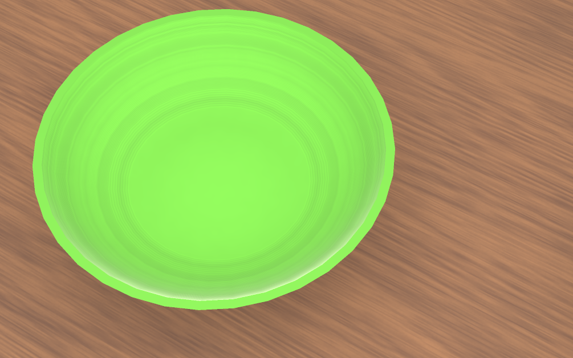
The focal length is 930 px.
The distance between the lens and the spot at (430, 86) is 35.5 cm.
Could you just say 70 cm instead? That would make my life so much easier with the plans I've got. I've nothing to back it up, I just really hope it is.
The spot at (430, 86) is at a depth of 35.5 cm.
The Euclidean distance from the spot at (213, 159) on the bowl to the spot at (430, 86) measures 8.9 cm.
